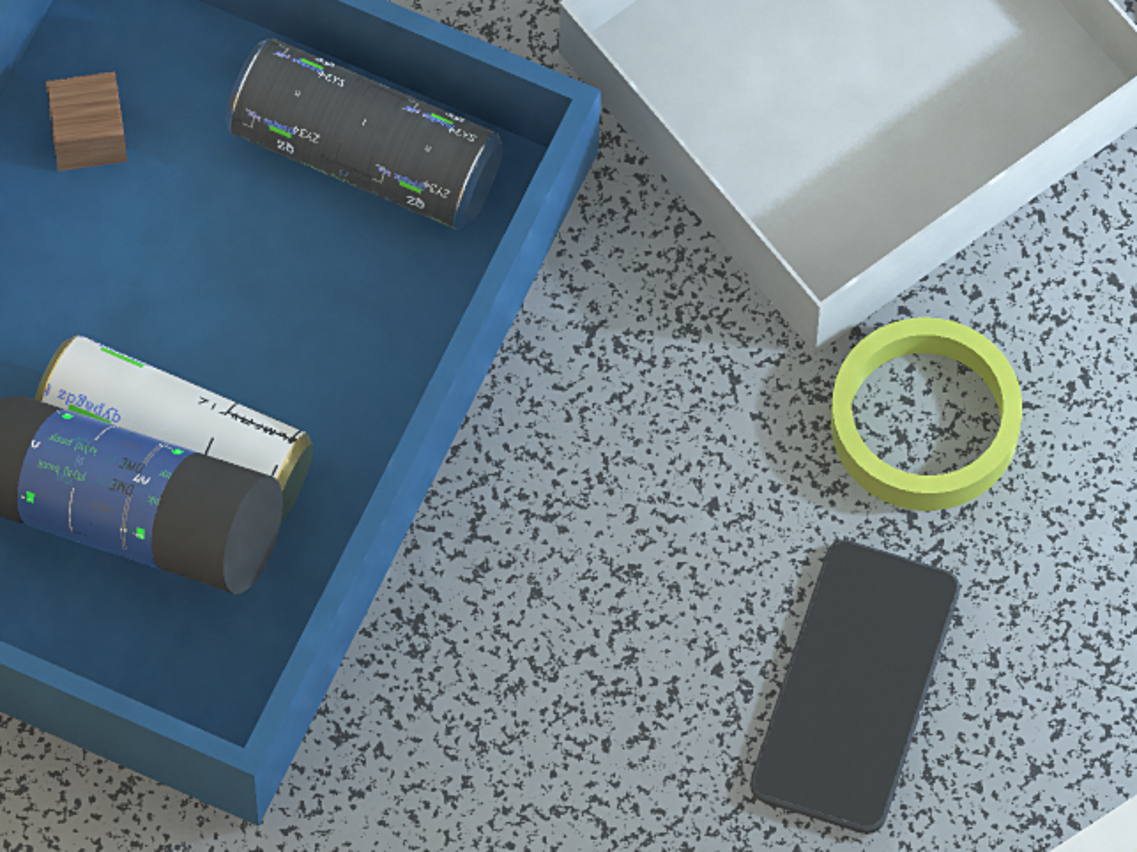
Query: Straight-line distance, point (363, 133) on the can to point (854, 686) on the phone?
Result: 0.37 m
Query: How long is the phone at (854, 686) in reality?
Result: 0.14 m
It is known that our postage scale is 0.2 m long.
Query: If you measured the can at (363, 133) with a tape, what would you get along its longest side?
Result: 0.14 m
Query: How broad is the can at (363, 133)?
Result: 0.05 m
